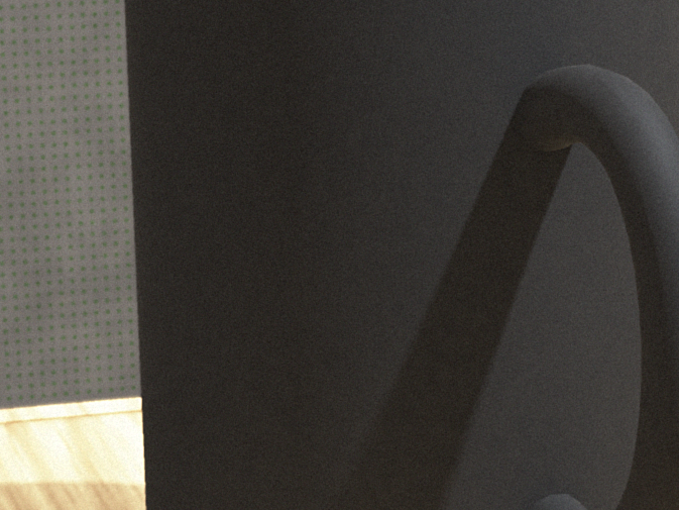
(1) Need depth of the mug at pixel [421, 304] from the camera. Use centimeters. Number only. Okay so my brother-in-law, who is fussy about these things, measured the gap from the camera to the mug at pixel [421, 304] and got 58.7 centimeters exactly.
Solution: 58.7
